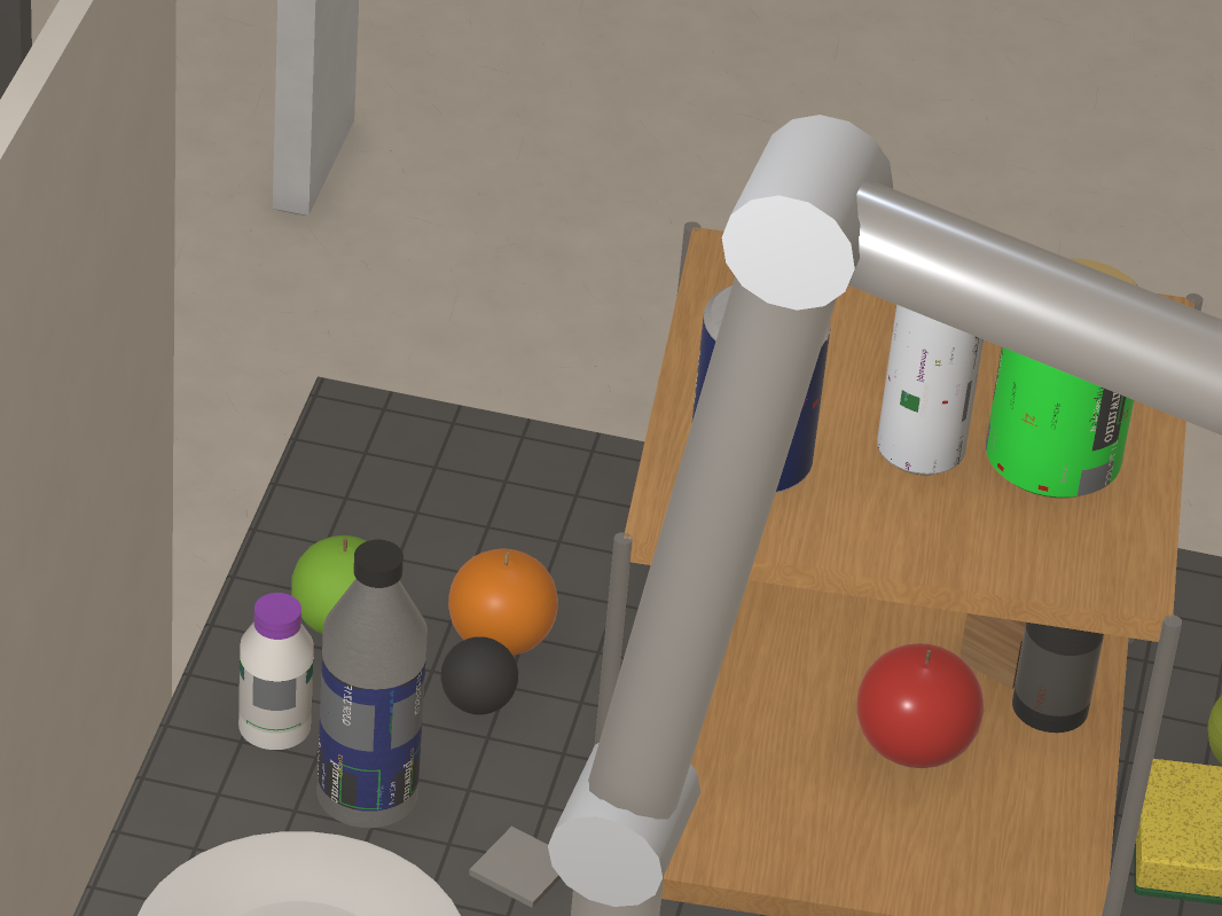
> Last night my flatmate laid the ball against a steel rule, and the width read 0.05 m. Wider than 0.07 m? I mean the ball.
nope
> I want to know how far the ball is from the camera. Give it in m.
Depth: 2.81 m.
